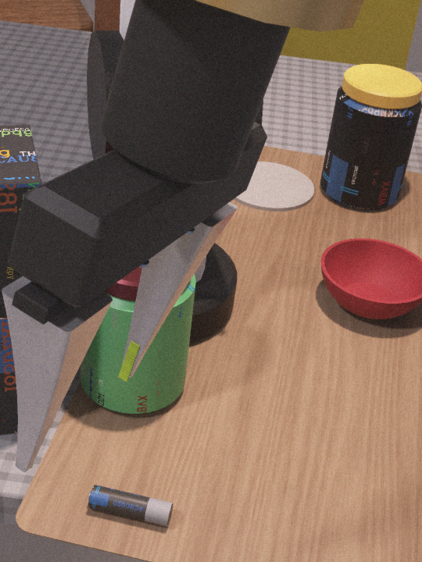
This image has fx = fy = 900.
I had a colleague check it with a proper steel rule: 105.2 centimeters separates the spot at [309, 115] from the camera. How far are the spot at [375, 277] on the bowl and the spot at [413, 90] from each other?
A string stretched from the spot at [375, 277] on the bowl to the spot at [413, 90] would measure 18.4 centimeters.

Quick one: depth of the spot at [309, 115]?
The range from the camera to the spot at [309, 115] is 105.2 centimeters.

